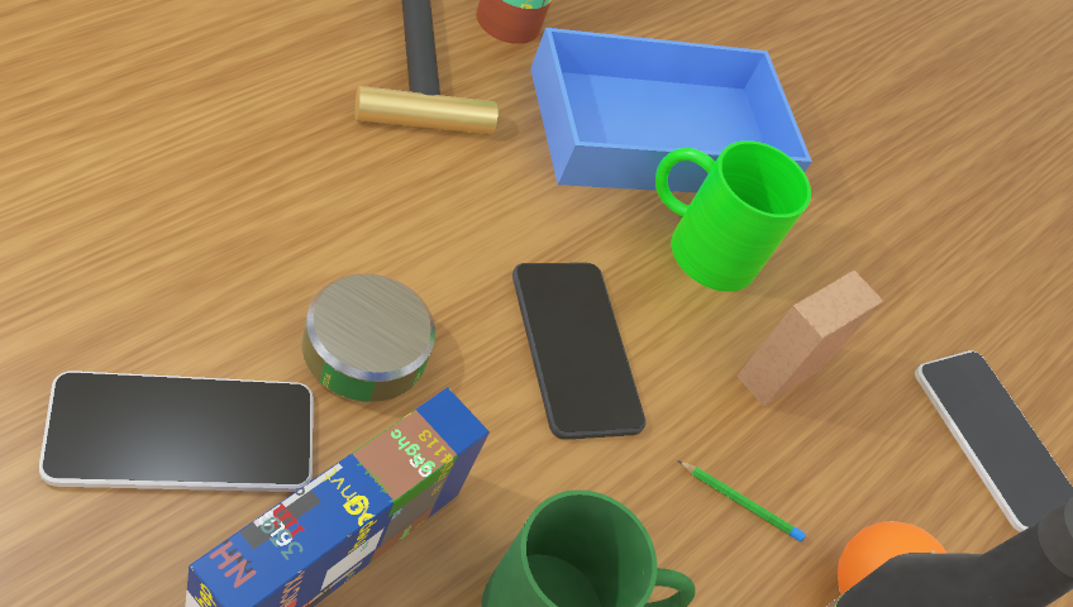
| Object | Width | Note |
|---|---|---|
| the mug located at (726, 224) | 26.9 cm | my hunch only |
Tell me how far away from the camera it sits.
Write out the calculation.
Actual size ≈ 11.1 cm
Opposite edges: (662, 160), (778, 244)
Size in the image = sqrt((778 - 662)^2 + (244 - 160)^2) = 143 px
Focal length ≈ 1110 px
Distance = focal length * actual size / size in the image = 1110 * 11.1 / 143 = 86.2 cm
